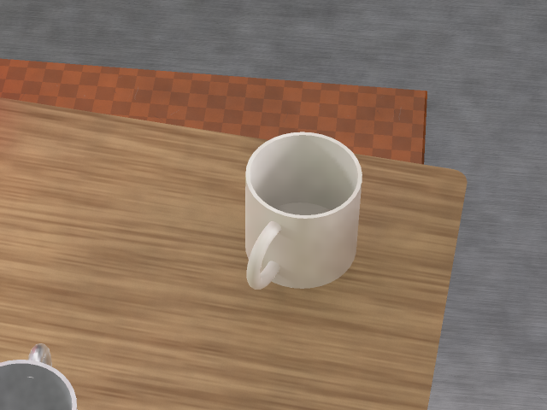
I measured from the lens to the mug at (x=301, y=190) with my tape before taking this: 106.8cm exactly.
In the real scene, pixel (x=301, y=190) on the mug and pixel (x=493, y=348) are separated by 84.7cm, point to point.
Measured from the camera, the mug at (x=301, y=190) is 106.8cm away.
